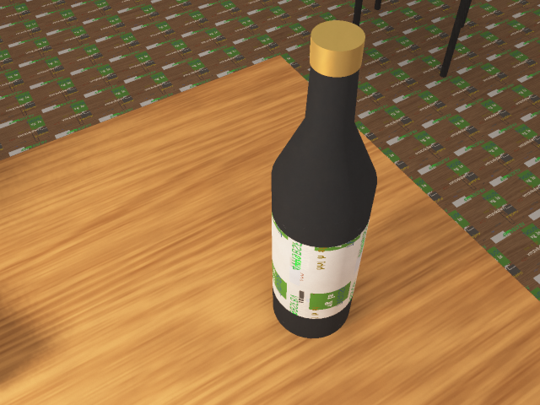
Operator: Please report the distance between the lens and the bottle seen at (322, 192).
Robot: 35.3 centimetres
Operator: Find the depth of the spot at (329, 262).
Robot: 40.5 centimetres
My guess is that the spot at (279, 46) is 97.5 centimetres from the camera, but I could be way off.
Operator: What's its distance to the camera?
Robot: 228.5 centimetres
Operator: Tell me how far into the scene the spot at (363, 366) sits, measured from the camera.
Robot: 48.7 centimetres
